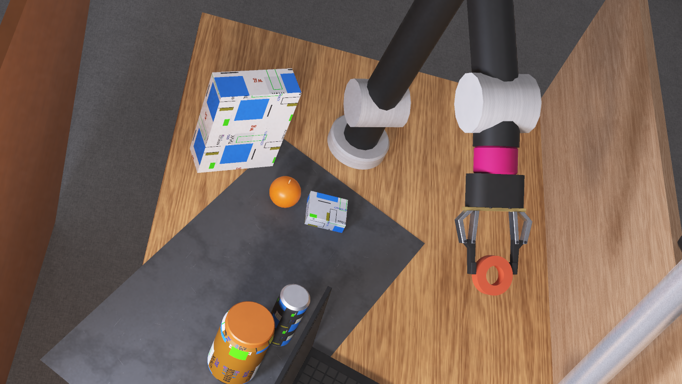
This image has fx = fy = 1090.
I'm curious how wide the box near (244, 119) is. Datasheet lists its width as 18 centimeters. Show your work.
Real span: about 18.0 cm (given)
There's nothing to calculate: the width is 18.0 cm.
